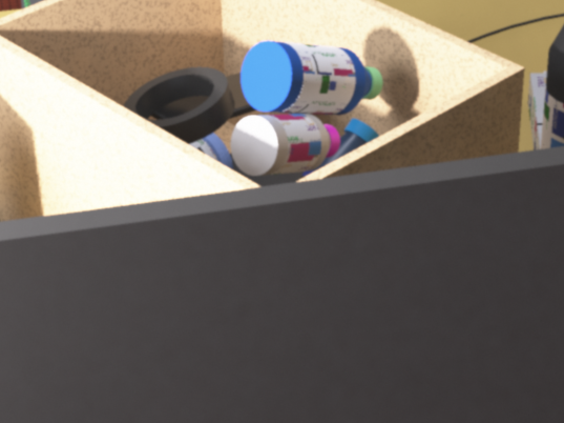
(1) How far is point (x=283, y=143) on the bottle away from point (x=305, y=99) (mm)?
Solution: 50 millimetres
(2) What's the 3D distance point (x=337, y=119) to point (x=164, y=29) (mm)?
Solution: 197 millimetres
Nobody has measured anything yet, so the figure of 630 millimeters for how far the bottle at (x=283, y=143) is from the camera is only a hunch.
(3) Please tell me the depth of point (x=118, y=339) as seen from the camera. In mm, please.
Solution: 1041 millimetres
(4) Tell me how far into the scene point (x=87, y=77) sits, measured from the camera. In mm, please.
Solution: 1625 millimetres
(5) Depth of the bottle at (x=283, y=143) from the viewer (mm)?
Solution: 1410 millimetres
